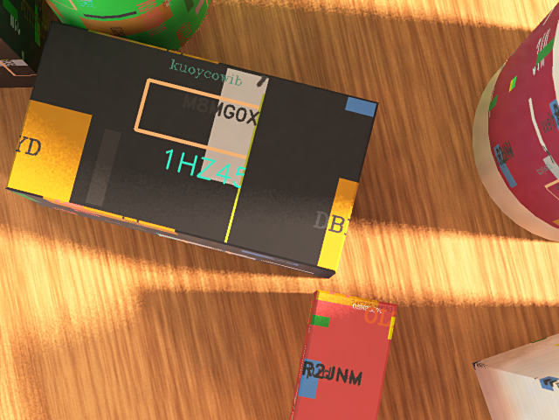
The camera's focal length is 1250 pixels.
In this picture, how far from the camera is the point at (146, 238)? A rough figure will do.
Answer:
Roughly 52 cm.
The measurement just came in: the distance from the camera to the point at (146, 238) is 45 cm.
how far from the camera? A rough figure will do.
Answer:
The answer is 45 cm.
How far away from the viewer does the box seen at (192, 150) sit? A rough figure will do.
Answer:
39 cm from the camera.
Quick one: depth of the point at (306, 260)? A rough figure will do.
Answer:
39 cm from the camera.
